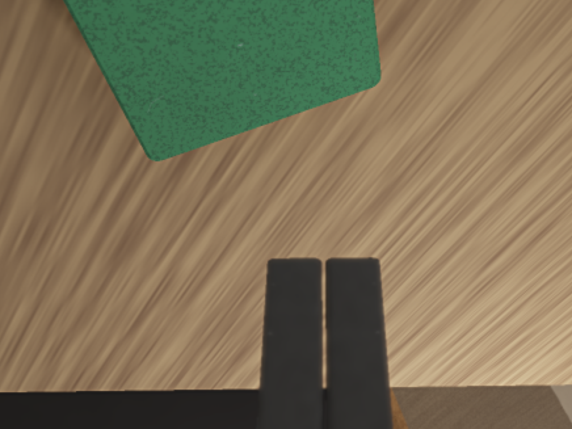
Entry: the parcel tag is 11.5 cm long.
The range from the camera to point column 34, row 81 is 20.1 cm.
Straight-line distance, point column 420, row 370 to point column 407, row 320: 7.6 cm.
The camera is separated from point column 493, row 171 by 30 cm.
